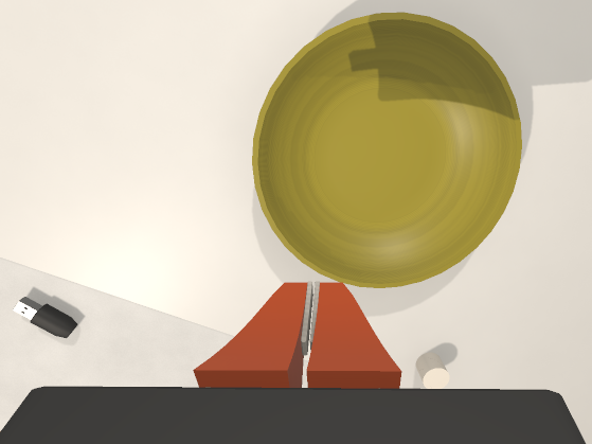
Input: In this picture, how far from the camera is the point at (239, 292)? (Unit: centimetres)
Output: 26.2 cm
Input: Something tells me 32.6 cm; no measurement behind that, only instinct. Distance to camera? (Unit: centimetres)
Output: 26.2 cm
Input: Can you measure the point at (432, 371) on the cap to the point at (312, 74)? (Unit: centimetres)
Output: 20.8 cm
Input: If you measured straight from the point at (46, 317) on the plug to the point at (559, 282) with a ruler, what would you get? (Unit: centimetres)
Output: 34.3 cm
